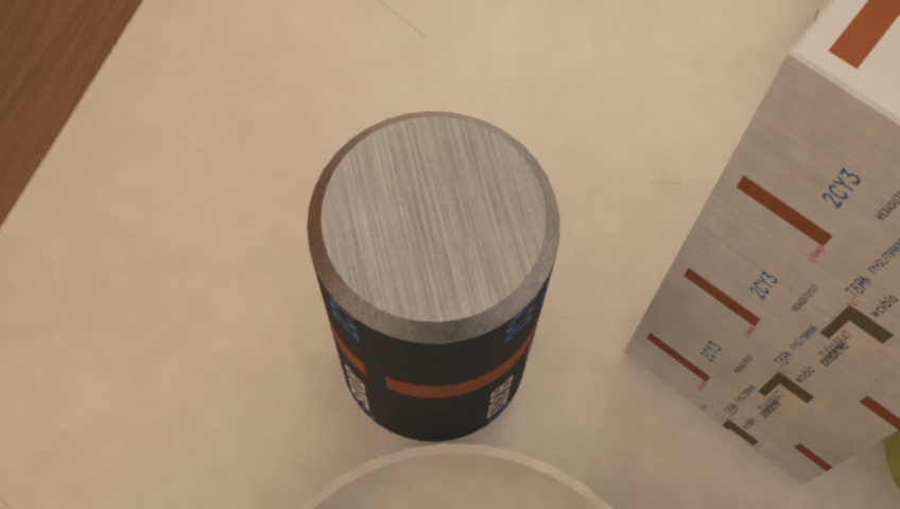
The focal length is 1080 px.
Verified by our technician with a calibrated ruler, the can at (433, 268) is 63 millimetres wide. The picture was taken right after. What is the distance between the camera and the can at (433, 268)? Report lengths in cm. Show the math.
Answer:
Physical size ≈ 6.3 cm, as given
Opposite edges: (325, 305), (558, 241)
Apparent size = √((558 − 325)² + (305 − 241)²) = 242 px
Depth = focal length × physical size / apparent size = 1080 × 6.3 / 242 = 28.1 cm
